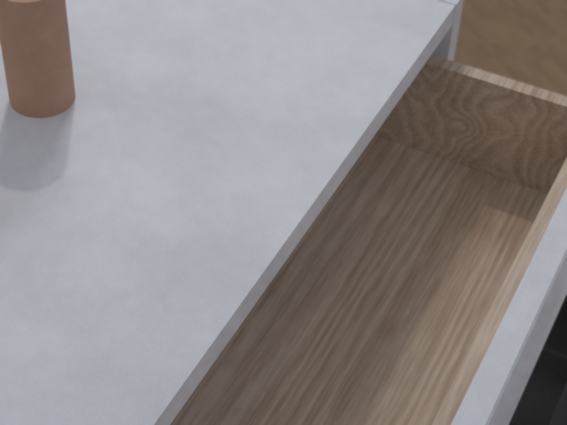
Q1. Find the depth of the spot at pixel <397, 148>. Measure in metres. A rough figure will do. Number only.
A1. 0.64

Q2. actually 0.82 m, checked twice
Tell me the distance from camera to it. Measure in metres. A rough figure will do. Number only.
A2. 0.82

